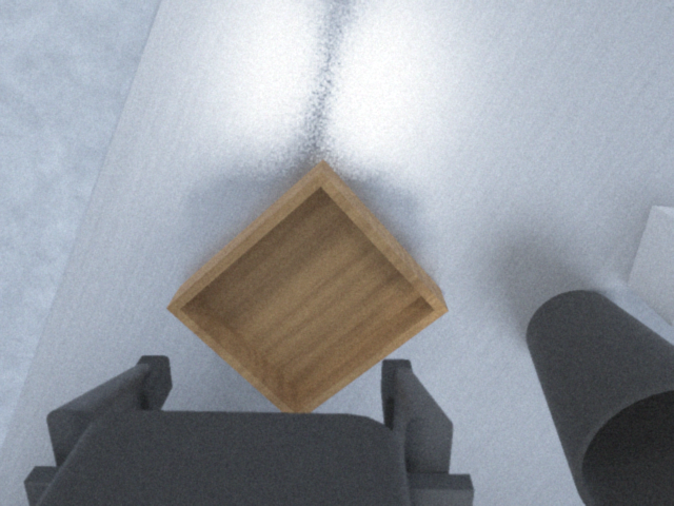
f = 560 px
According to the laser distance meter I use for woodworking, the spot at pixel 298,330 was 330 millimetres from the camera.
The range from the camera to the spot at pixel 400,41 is 272 millimetres.
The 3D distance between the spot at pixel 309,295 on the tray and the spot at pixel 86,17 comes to 1067 millimetres.
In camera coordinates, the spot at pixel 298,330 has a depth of 330 millimetres.
